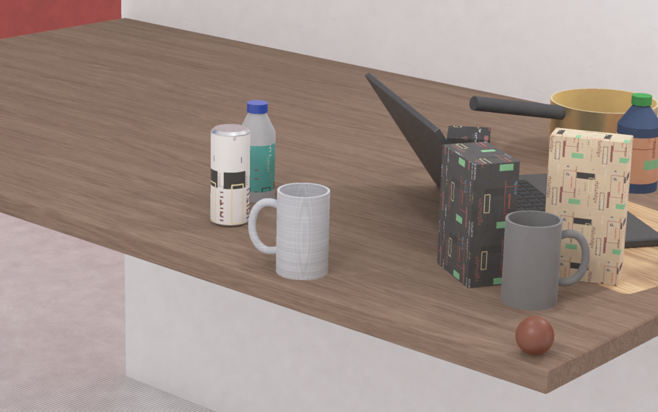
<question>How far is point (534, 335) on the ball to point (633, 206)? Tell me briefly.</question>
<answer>It comes to 2.1 feet.</answer>
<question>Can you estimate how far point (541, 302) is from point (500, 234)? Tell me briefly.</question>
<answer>Around 0.4 feet.</answer>
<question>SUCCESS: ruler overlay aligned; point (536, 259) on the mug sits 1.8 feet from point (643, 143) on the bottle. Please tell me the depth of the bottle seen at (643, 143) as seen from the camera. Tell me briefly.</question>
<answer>8.1 feet.</answer>
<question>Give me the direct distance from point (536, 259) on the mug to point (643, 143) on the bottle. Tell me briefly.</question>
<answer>It comes to 1.8 feet.</answer>
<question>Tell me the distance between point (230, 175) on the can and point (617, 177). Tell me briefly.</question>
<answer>Straight line: 1.7 feet.</answer>
